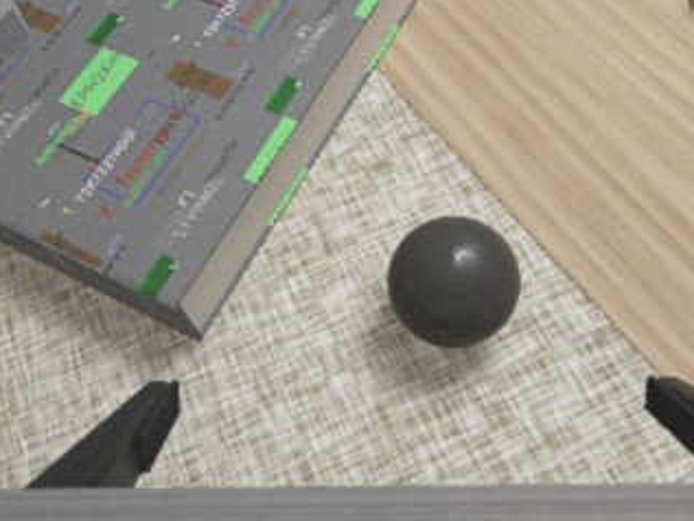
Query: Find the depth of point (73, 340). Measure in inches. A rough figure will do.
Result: About 9 inches.
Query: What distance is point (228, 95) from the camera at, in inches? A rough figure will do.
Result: I'd say 9 inches.
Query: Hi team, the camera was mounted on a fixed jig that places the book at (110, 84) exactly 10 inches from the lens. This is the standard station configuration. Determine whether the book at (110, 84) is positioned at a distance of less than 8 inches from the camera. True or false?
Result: false
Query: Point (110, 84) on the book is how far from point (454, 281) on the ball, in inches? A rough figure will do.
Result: Straight line: 6 inches.
